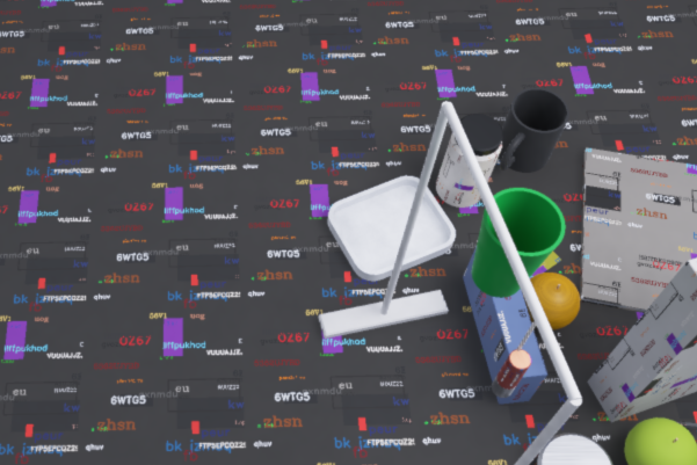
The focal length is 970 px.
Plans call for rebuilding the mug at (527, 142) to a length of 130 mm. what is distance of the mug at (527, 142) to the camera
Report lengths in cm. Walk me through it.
Physical size ~ 11.4 cm
Endpoints: (516, 170), (548, 91)
Size in the image = sqrt((548 - 516)**2 + (170 - 91)**2) = 85 px
Depth = focal length * physical size / size in the image = 970 * 11.4 / 85 = 130.1 cm
